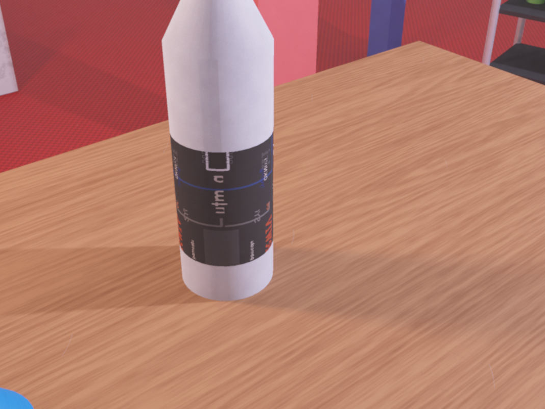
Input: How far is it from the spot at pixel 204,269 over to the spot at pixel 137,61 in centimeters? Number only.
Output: 240.9
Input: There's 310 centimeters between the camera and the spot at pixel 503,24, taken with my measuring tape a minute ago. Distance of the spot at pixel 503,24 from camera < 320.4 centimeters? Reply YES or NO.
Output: YES.
